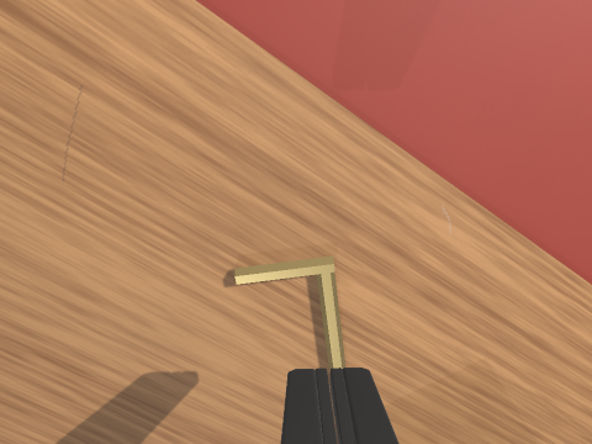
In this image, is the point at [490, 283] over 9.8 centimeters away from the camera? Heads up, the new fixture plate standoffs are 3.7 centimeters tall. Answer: yep
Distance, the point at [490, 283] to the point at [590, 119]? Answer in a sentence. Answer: I'd say 5.4 centimeters.
